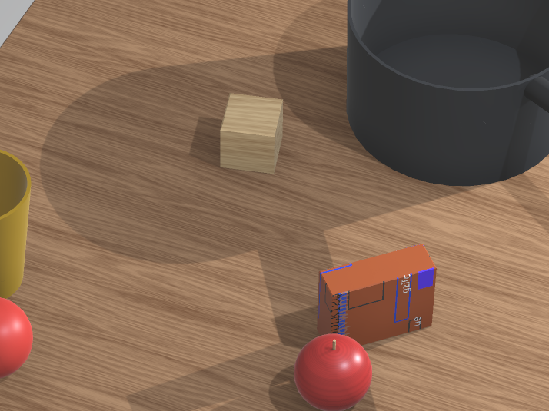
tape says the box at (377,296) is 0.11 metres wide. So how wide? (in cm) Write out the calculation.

Real span = 11.0 cm (your figure)
There's nothing to calculate: the width is 11.0 cm.
